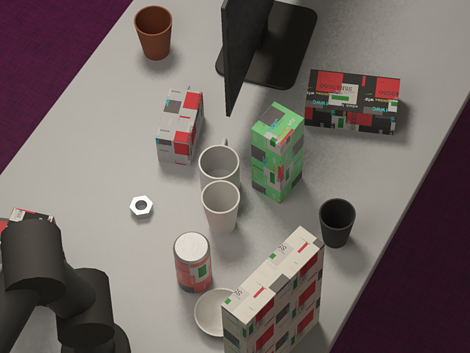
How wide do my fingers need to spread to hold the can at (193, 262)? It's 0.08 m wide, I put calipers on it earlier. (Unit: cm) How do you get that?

Actual span = 8.0 cm, as given
There's nothing to calculate: the width is 8.0 cm.
